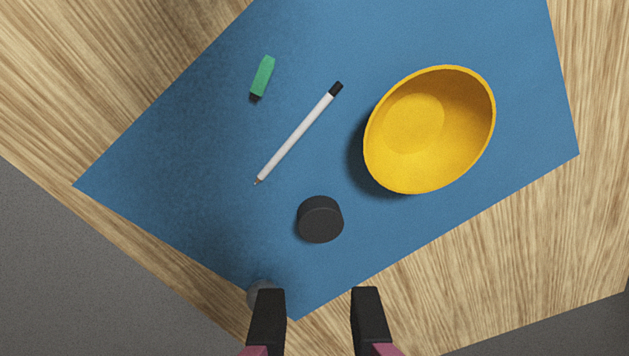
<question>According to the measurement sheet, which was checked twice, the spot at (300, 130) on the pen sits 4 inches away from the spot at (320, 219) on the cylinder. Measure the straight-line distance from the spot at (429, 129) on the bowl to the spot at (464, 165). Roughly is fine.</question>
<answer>2 inches</answer>
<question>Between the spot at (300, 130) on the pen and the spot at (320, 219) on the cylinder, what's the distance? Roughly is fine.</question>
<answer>4 inches</answer>
